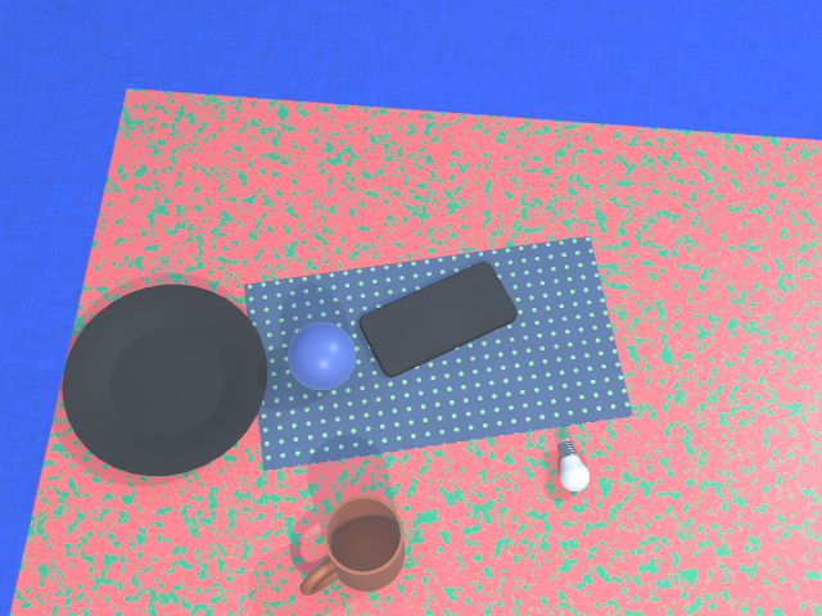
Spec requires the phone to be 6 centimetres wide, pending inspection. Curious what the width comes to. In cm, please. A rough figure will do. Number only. 7
